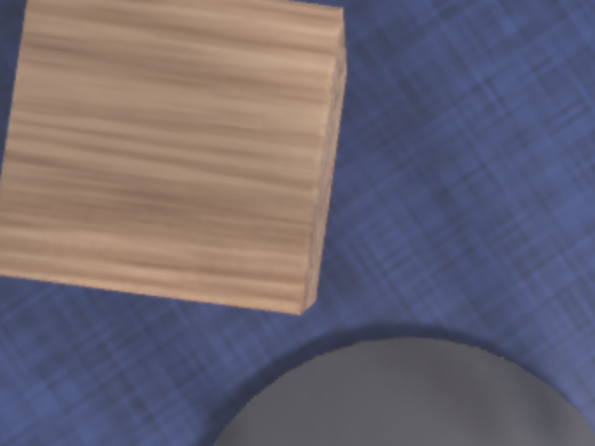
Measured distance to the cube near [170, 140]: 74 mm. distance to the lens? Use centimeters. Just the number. 7.4
